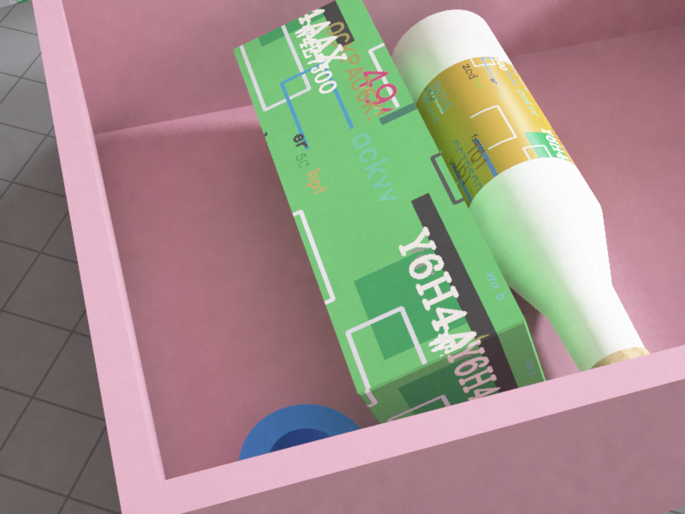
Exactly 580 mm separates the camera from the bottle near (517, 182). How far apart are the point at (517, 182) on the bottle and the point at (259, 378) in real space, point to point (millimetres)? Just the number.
191
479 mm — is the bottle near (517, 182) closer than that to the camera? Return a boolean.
False
